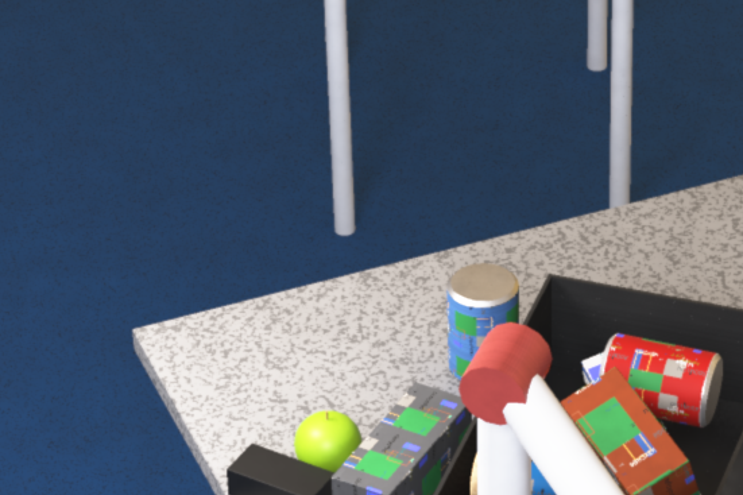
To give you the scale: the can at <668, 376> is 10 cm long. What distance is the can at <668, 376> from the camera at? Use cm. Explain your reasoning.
Actual size = 10.0 cm (given)
Endpoints: (600, 367), (719, 392)
Apparent size = √((719 - 600)² + (392 - 367)²) = 122 px
Focal length ≈ 3710 px
Depth = focal length × actual size / apparent size = 3710 × 10.0 / 122 = 304.1 cm
